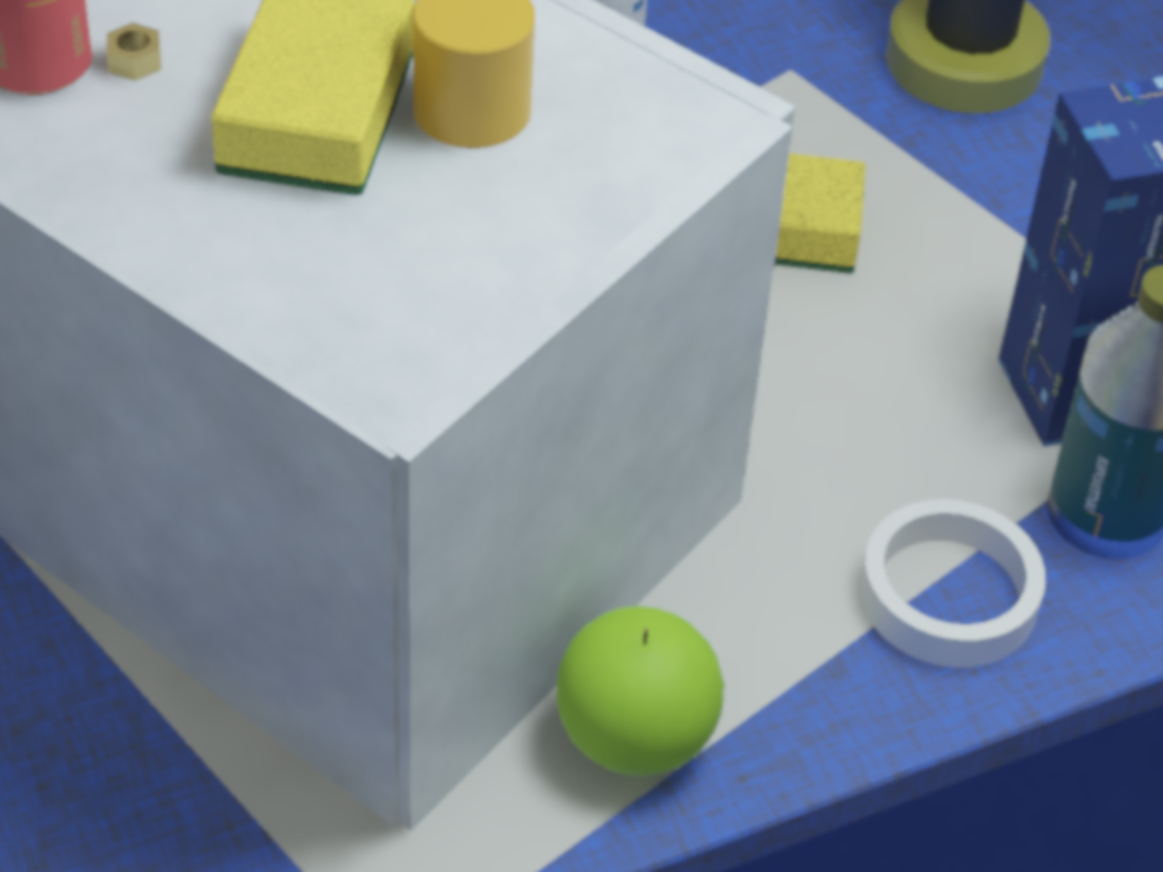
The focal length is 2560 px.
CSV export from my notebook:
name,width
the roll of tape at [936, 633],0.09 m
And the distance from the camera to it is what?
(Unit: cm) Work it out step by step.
True size = 9.0 cm (your figure)
Edge pixels: (865, 562), (1040, 605)
Size in pixels = sqrt((1040 - 865)^2 + (605 - 562)^2) = 180 px
Distance from the camera = focal length * true size / size in pixels = 2560 * 9.0 / 180 = 128.0 cm
